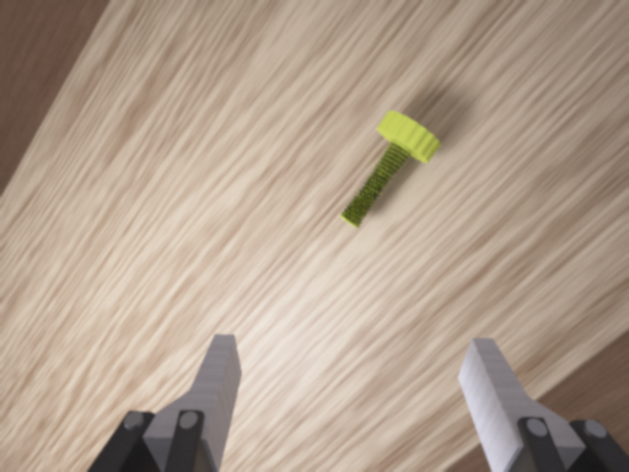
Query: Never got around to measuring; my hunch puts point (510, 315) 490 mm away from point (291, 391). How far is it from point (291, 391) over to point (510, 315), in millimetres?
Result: ~201 mm.
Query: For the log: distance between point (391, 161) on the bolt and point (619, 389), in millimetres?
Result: ~1156 mm.
